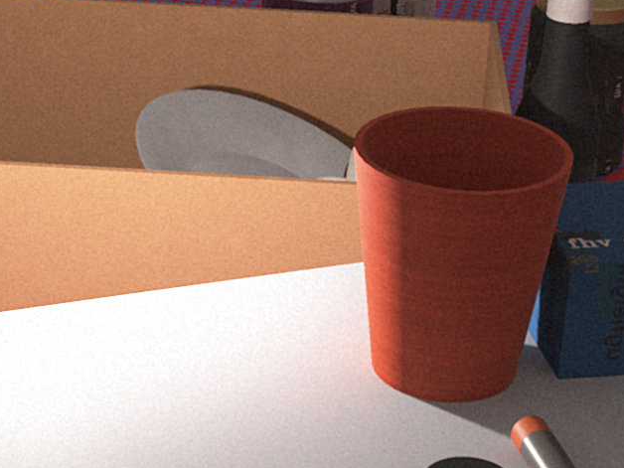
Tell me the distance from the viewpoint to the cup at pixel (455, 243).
0.668 m
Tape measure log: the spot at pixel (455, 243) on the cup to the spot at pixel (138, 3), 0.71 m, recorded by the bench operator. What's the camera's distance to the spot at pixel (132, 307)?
0.77 m
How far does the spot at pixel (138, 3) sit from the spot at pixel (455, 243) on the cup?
0.71 m
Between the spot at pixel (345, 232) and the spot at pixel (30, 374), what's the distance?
0.39 m
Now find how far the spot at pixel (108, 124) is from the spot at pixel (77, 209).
0.306 m
